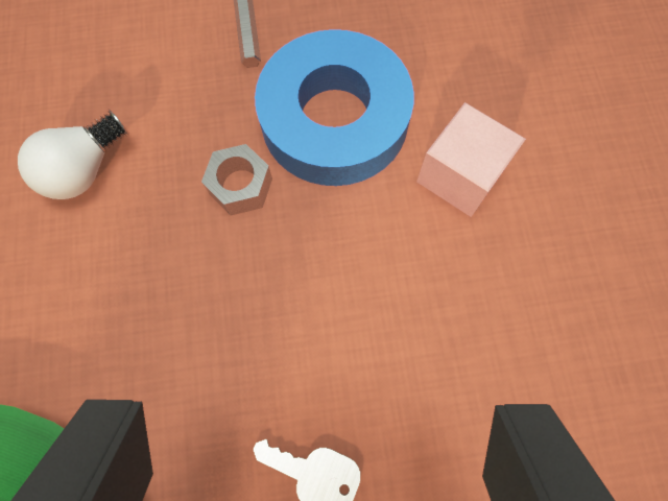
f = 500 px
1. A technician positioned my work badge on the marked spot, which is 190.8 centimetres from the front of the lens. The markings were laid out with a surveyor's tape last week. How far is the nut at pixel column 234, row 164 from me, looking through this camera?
22.6 centimetres
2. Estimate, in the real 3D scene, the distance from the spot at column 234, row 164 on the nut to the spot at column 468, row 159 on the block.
10.1 centimetres
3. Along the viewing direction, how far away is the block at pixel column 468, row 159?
20 centimetres
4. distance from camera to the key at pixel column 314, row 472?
19.1 centimetres
